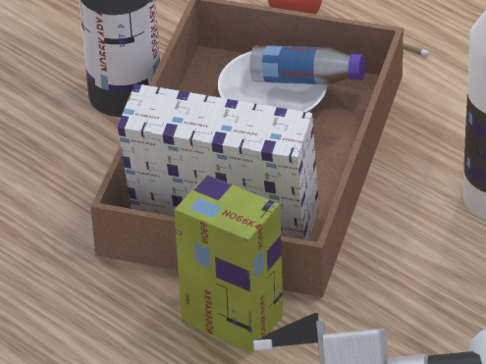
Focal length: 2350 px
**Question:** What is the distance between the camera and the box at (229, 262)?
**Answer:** approximately 2.42 metres

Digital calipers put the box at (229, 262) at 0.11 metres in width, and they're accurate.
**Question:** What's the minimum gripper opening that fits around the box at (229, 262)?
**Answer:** 0.11 metres

